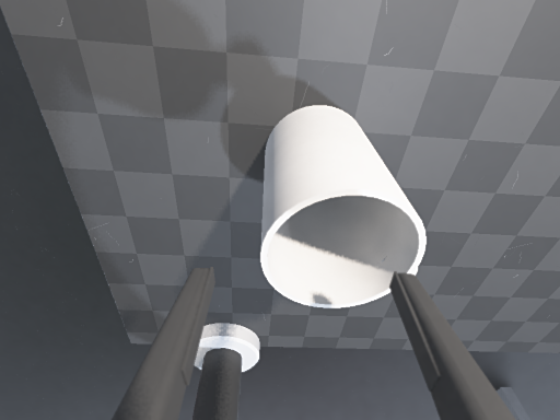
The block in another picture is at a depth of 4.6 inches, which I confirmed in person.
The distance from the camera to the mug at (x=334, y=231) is 8.5 inches.
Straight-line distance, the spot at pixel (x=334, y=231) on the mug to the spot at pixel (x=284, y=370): 82.7 inches.
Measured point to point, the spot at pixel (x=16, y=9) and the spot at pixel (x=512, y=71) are 12.3 inches apart.
